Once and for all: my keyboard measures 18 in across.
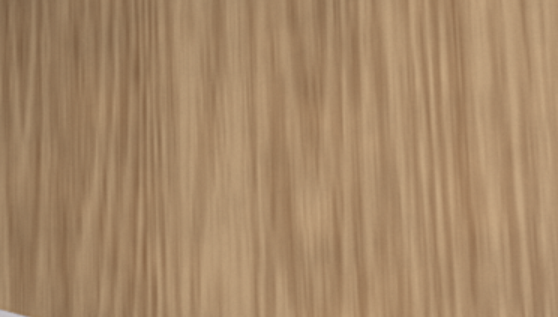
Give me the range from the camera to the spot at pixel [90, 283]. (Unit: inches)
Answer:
10.8
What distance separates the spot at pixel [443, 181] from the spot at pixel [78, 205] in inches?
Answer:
6.5
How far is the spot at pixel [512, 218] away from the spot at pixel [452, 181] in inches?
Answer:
1.1
